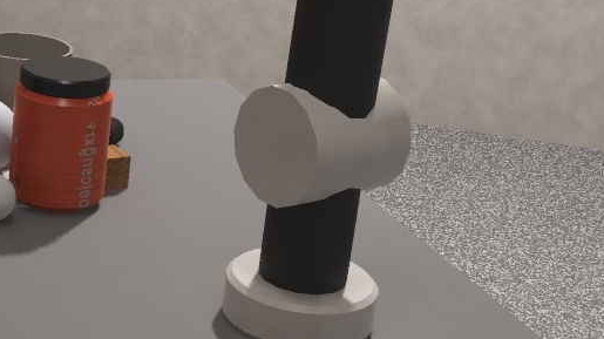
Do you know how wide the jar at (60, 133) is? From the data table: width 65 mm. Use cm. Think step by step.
True span ≈ 6.5 cm (given)
Answer: 6.5 cm
